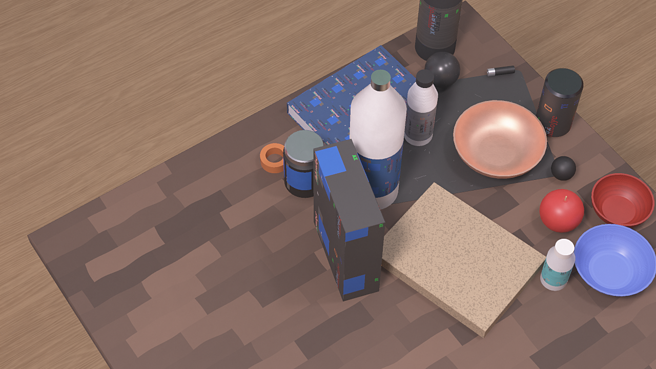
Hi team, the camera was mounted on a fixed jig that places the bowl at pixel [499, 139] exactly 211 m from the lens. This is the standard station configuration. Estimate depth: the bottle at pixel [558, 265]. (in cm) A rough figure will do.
approx. 189 cm
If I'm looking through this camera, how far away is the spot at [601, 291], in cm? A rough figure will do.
approx. 191 cm
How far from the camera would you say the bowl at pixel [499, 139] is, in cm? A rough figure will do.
Roughly 211 cm. The 211 m figure must have the wrong number or unit.
